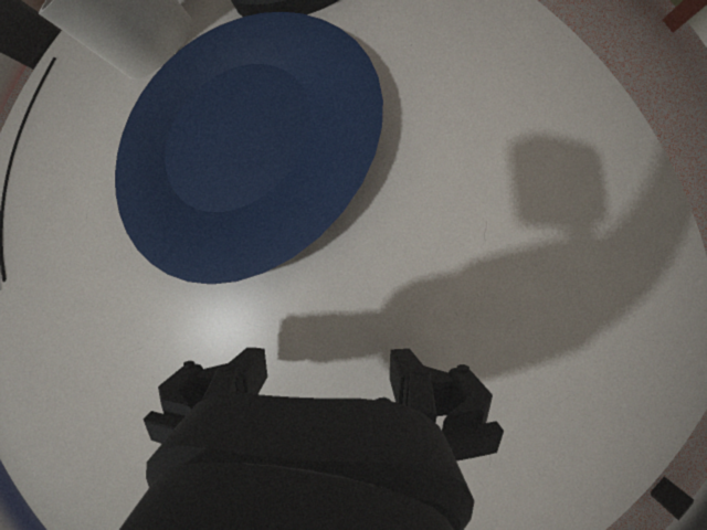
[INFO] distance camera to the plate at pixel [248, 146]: 127 mm.
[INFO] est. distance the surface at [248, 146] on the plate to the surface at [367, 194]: 65 mm.
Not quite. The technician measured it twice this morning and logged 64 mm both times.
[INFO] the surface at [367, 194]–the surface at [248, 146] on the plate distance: 64 mm.
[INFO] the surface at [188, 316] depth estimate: 133 mm.
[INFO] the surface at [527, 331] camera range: 119 mm.
